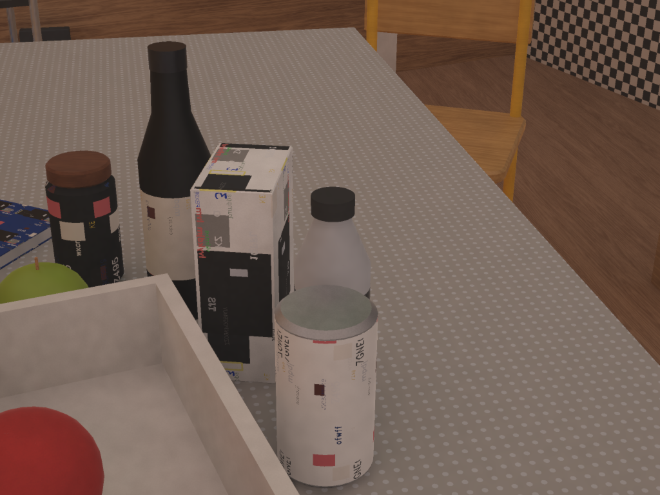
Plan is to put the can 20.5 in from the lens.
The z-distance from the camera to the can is 24.4 in.
